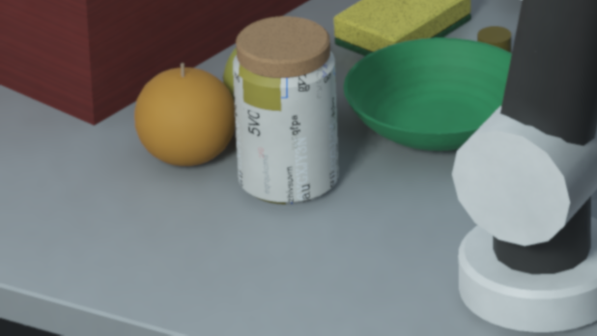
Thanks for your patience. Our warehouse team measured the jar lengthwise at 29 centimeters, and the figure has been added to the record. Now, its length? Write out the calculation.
Physical span = 29.0 cm (your figure)
Answer: 29.0 cm
